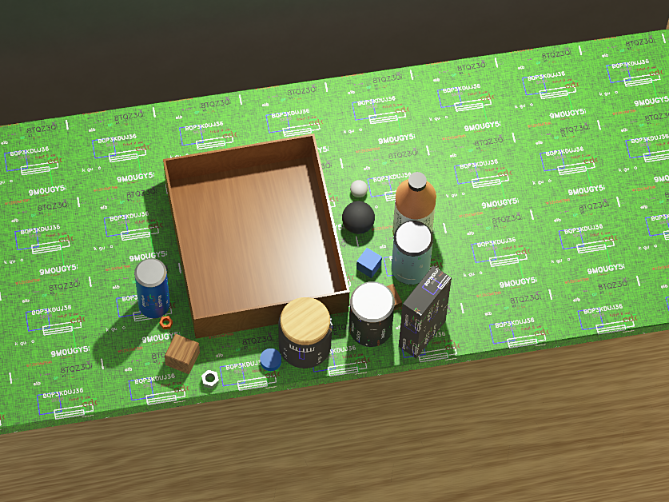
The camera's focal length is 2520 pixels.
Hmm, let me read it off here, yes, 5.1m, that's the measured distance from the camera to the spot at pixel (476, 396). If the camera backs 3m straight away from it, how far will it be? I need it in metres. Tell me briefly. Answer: It works out to 8.1m.
